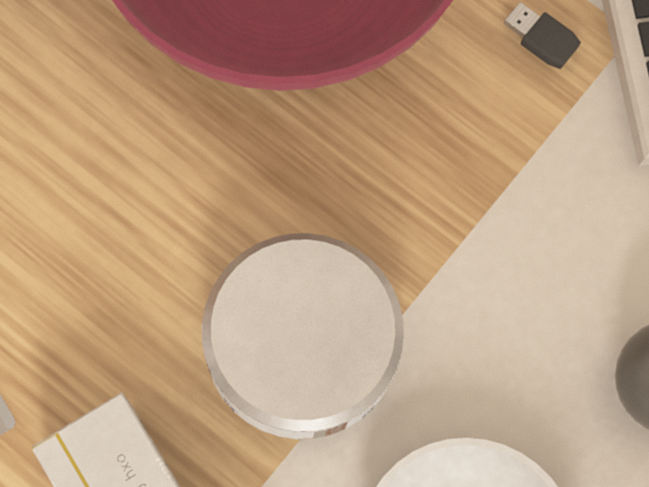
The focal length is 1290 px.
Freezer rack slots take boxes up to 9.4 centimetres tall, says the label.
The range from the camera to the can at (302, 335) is 53.6 centimetres.
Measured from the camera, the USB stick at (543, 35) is 60.5 centimetres away.
